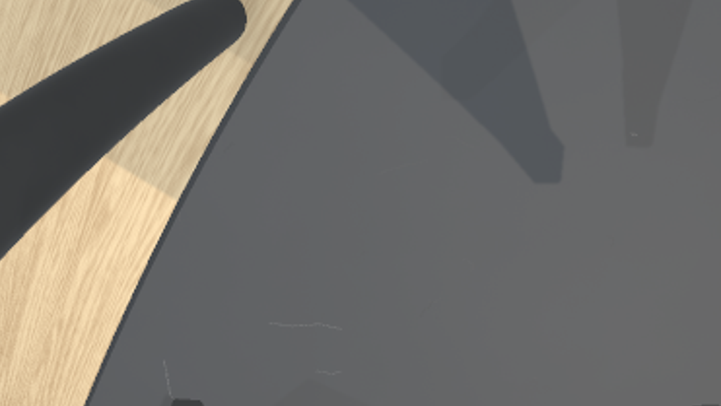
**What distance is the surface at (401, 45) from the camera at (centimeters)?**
Around 15.3 centimetres

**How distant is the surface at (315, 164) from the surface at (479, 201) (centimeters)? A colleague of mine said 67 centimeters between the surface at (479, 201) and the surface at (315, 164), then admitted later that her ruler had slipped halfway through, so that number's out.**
Around 4.4 centimetres

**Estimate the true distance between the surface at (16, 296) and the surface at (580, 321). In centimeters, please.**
Around 131.7 centimetres

